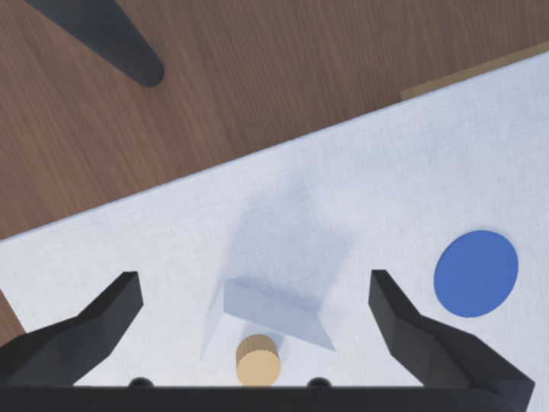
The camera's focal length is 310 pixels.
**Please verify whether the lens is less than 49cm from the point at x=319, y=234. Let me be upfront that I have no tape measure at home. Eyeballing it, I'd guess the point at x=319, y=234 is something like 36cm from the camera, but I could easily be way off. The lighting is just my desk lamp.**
Yes

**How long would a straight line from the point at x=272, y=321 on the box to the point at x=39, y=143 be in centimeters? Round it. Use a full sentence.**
The distance from the point at x=272, y=321 on the box to the point at x=39, y=143 is 88cm.

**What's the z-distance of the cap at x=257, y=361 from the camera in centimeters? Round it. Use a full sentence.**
Along the camera's viewing axis, the cap at x=257, y=361 is 24cm out.

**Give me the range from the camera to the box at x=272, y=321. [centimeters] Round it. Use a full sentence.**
Along the camera's viewing axis, the box at x=272, y=321 is 27cm out.

